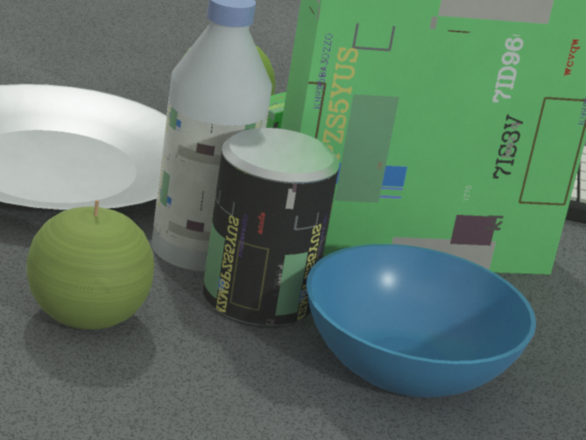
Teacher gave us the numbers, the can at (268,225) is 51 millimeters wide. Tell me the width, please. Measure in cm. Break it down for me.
True size = 5.1 cm, as given
There's nothing to calculate: the width is 5.1 cm.
